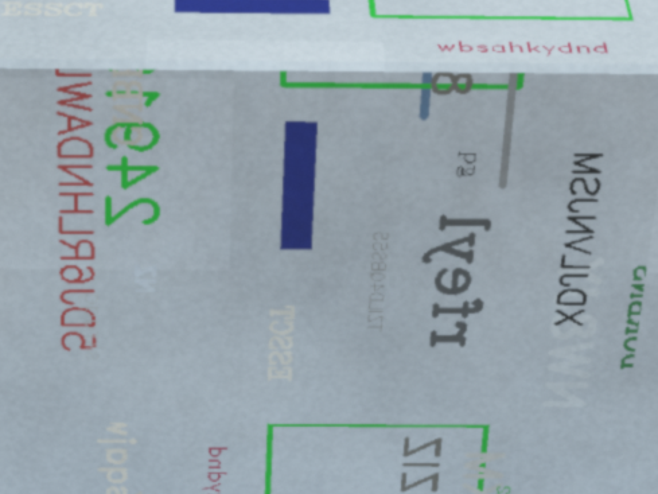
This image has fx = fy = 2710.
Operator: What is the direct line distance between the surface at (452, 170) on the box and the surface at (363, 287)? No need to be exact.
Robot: 2 cm
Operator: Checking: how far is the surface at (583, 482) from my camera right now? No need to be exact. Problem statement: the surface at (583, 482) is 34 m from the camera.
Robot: That 34 m doesn't fit this picture. I'd estimate 34 cm.
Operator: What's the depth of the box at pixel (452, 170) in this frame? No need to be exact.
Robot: 31 cm
